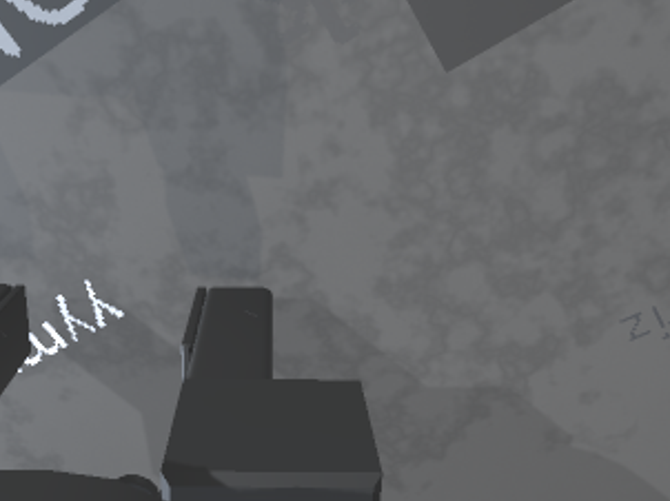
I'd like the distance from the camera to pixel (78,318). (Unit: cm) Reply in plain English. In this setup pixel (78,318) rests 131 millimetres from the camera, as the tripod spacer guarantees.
It's 13.1 cm, as stated.

